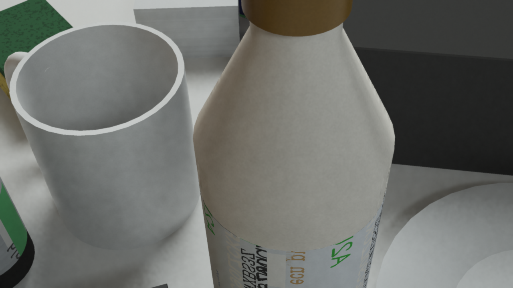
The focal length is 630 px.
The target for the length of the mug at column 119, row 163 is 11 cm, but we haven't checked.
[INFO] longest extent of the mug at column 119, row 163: 12.5 cm
